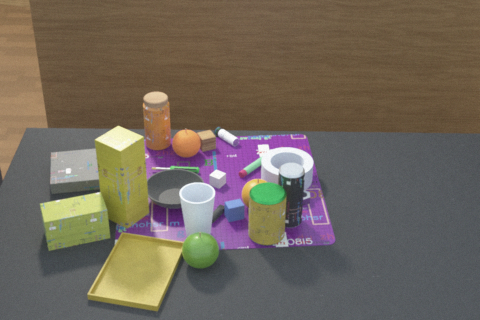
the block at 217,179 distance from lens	1.76m
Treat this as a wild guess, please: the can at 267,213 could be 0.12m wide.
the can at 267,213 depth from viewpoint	1.56m
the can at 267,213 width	0.07m
